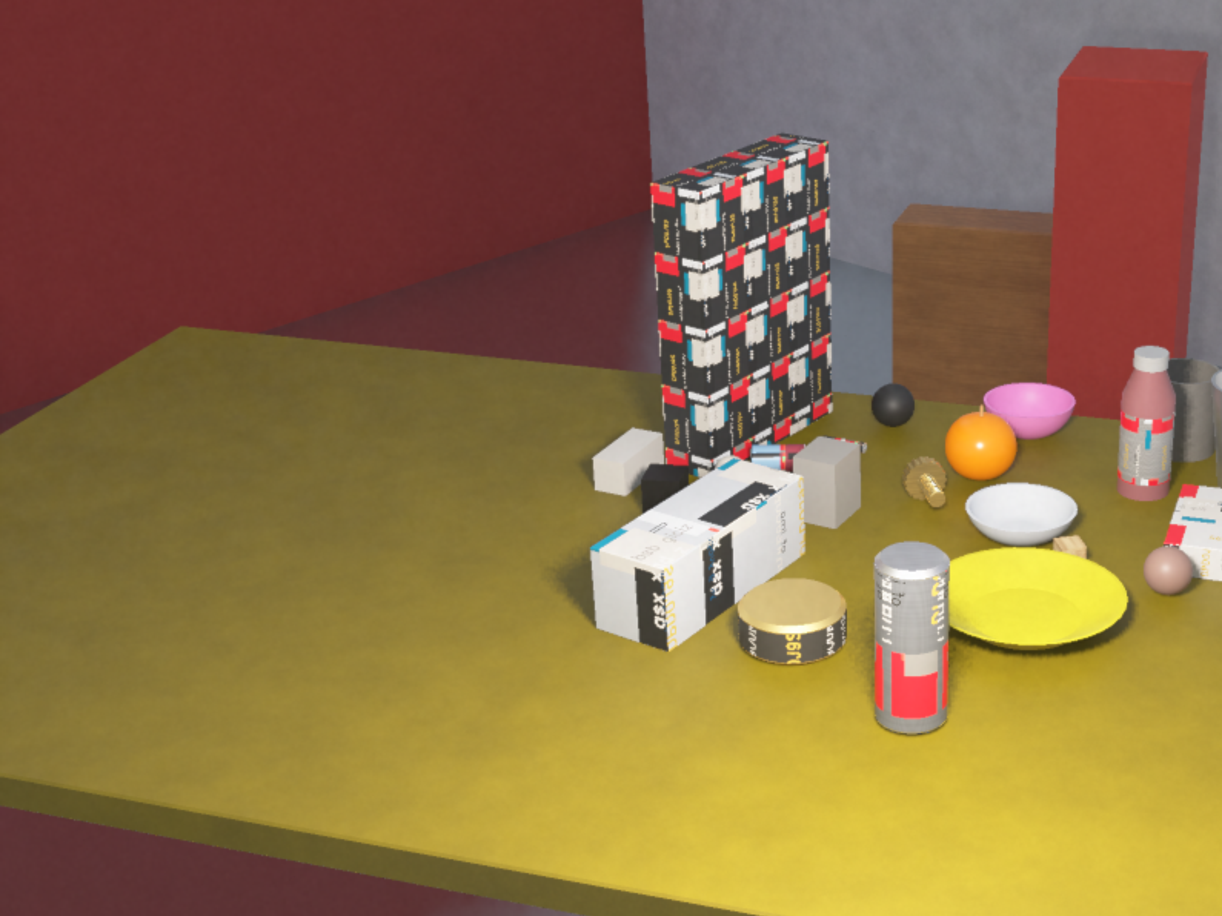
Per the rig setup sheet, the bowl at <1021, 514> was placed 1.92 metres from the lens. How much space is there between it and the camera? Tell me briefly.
The bowl at <1021, 514> sits 1.92 metres from the camera.

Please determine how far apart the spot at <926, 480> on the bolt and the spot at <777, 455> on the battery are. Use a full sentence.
The segment joining the spot at <926, 480> on the bolt and the spot at <777, 455> on the battery has a length of 0.17 metres.

